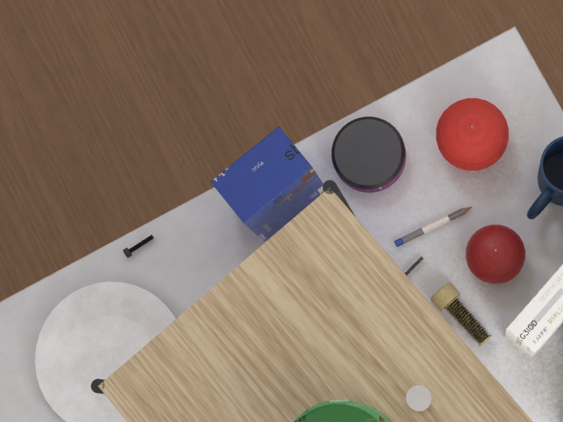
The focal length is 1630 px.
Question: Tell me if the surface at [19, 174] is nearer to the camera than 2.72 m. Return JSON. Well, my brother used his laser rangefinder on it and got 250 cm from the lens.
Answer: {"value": true}

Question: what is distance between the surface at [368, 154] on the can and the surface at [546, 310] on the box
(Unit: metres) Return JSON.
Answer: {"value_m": 0.27}

